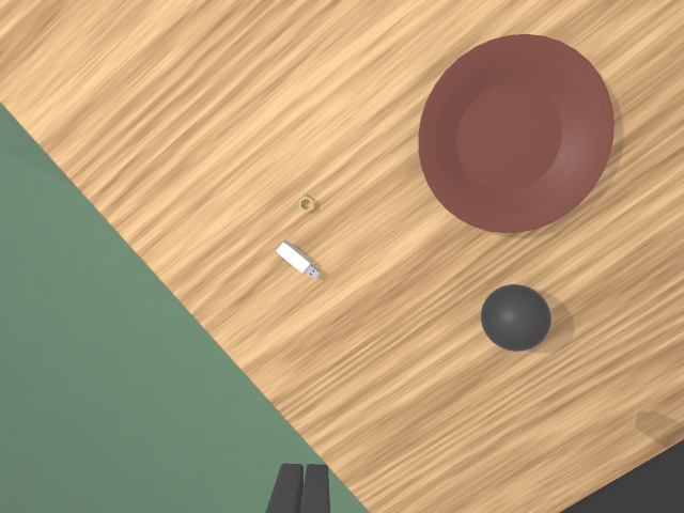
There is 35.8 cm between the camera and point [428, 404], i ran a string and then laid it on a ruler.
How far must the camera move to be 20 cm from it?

15.8 cm

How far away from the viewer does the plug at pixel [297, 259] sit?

32.5 cm

